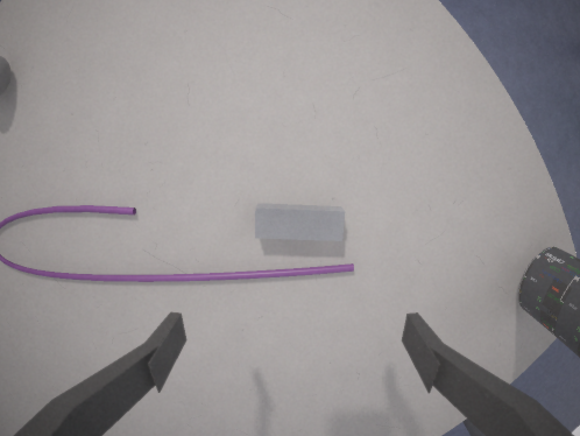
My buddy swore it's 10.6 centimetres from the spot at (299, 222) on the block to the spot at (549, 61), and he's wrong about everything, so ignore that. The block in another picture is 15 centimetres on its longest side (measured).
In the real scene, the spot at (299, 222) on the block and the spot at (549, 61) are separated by 133.8 centimetres, point to point.
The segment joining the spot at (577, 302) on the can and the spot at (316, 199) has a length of 23.2 centimetres.
